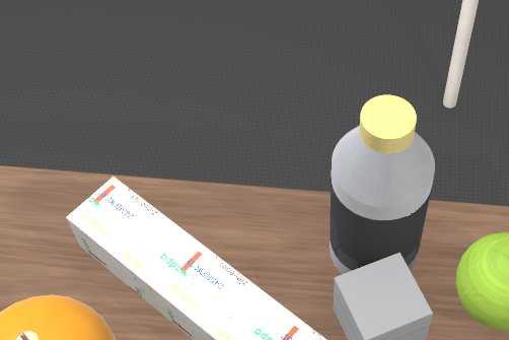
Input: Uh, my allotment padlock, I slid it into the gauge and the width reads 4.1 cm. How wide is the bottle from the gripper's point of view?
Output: 5.7 cm
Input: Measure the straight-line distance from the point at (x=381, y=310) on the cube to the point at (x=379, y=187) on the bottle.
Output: 7.9 cm
